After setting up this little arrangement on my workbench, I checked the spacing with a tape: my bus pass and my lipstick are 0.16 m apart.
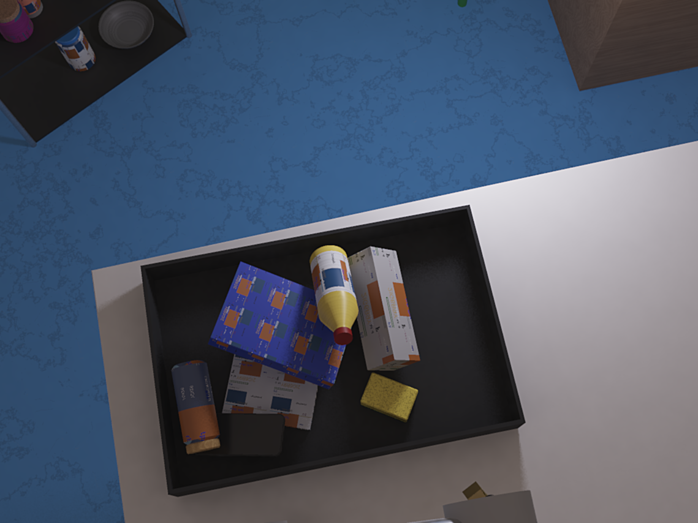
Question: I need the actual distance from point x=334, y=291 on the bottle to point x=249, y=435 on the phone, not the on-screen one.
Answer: About 0.29 m

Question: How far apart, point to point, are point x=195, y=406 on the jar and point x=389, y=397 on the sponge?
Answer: About 0.33 m

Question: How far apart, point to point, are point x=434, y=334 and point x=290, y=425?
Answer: About 0.3 m

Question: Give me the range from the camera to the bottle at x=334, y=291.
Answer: About 1.41 m

